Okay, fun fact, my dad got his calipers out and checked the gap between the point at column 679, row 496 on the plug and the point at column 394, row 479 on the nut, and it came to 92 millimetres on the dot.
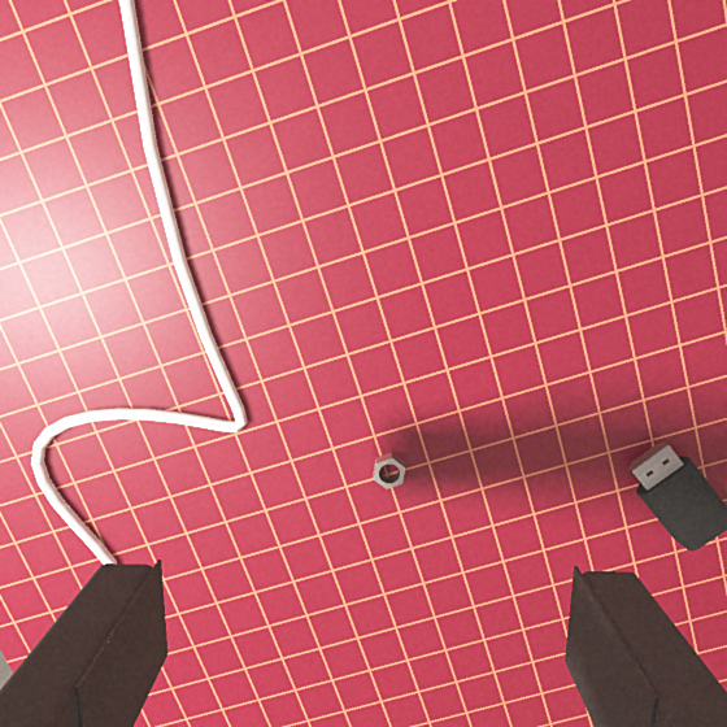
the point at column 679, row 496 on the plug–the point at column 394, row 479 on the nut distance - 92 millimetres
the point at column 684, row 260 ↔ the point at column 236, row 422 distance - 148 millimetres
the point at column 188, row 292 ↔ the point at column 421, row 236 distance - 72 millimetres
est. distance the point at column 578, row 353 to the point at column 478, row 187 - 61 millimetres
